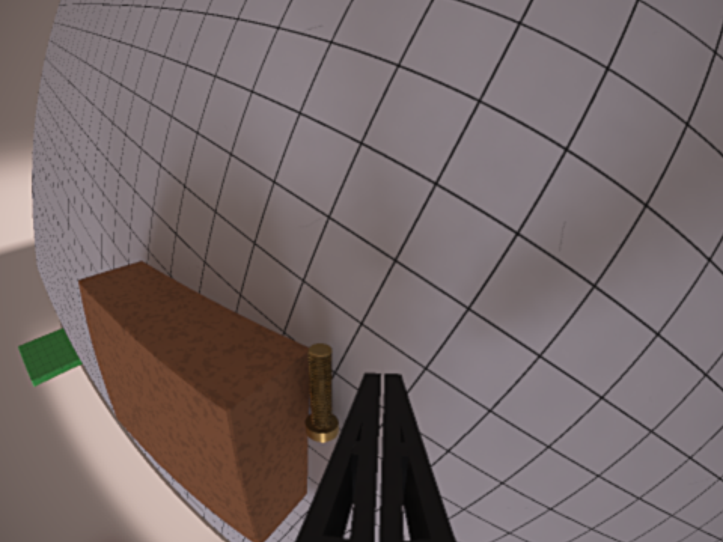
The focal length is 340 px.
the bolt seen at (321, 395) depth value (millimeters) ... 109
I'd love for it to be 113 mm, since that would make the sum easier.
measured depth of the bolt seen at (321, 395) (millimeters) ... 109
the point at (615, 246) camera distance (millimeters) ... 66
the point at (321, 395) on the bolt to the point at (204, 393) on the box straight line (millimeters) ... 39
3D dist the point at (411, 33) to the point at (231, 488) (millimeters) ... 155
